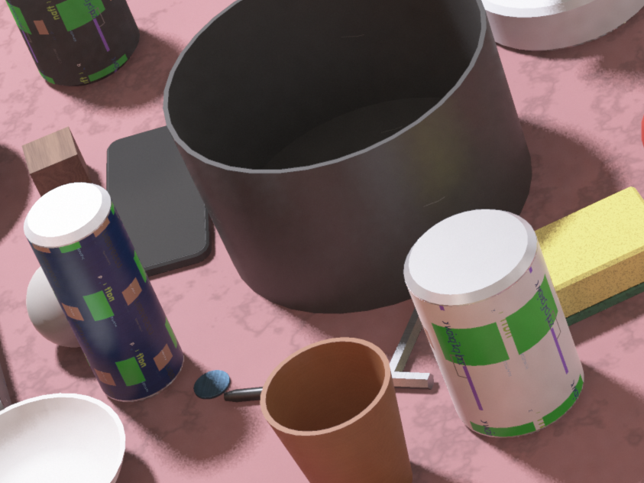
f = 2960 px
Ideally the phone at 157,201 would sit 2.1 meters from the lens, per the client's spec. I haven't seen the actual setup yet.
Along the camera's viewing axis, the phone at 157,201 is 1.87 meters out.
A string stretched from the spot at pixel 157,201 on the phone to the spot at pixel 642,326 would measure 0.36 meters.
